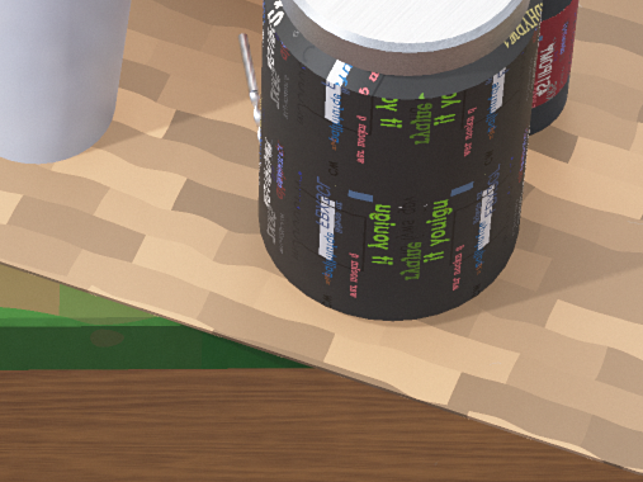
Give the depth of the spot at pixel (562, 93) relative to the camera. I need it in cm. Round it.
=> The camera is separated from the spot at pixel (562, 93) by 145cm.
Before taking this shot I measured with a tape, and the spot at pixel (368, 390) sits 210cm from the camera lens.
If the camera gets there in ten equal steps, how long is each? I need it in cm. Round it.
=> Going by the figure you gave, it's 21cm.
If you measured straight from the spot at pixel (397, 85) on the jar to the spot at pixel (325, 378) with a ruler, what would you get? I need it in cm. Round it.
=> The segment joining the spot at pixel (397, 85) on the jar and the spot at pixel (325, 378) has a length of 88cm.
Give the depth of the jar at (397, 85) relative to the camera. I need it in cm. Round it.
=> The depth of the jar at (397, 85) is 123cm.
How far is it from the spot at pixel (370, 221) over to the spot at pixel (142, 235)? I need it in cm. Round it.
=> The spot at pixel (370, 221) and the spot at pixel (142, 235) are 9cm apart.
